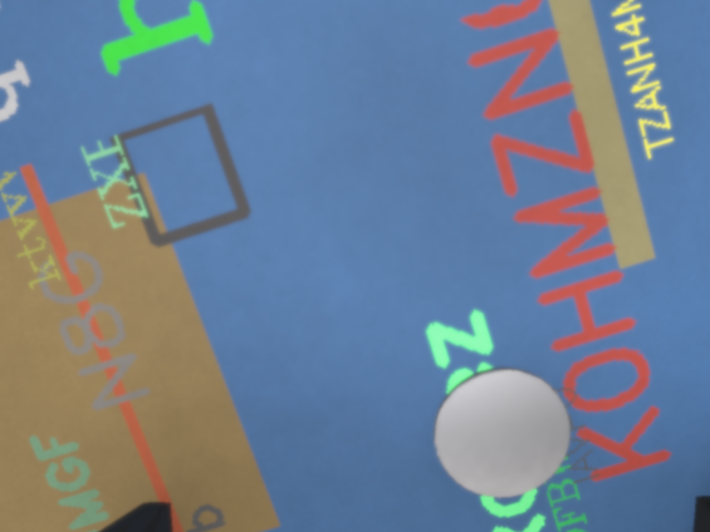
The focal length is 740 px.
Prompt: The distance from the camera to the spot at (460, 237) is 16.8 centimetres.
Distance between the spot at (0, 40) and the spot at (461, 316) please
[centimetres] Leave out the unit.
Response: 11.8

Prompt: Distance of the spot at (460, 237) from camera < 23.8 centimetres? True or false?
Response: True

